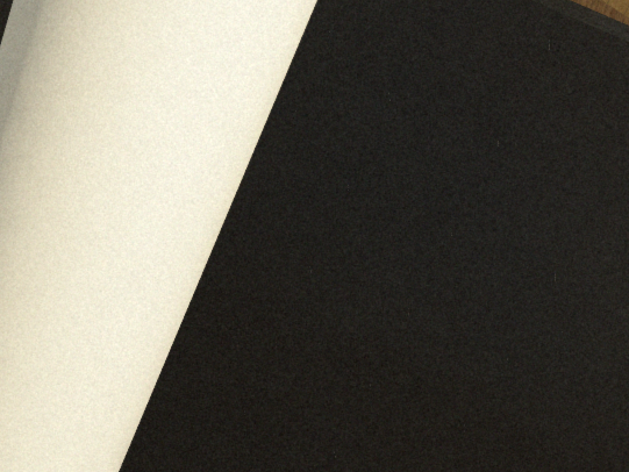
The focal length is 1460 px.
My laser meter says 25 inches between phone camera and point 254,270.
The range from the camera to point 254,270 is 25 inches.
